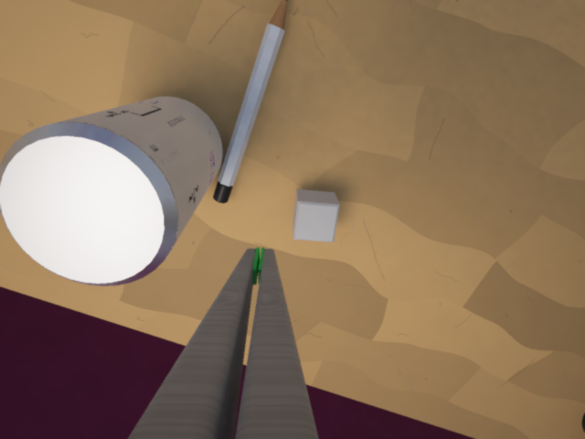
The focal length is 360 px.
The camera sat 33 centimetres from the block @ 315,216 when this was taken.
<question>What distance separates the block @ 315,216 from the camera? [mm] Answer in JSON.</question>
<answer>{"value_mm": 330}</answer>
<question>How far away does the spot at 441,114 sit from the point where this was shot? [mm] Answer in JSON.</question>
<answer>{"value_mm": 335}</answer>
